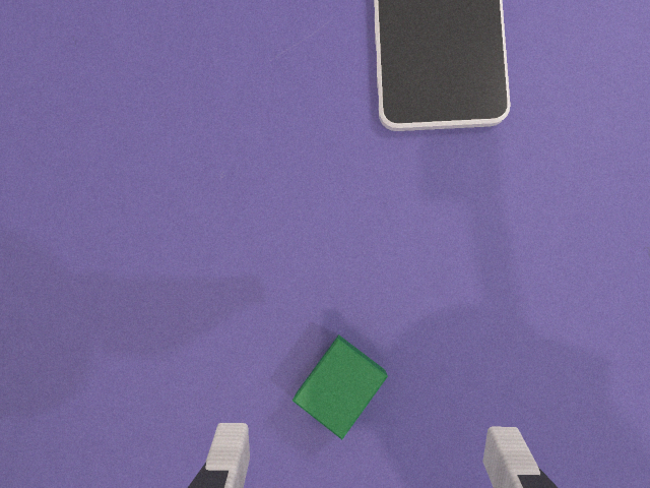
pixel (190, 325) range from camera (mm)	251
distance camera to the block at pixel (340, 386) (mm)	222
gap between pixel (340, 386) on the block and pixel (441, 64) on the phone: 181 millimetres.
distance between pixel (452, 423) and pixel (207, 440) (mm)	132
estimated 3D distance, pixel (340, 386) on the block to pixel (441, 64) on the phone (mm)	181
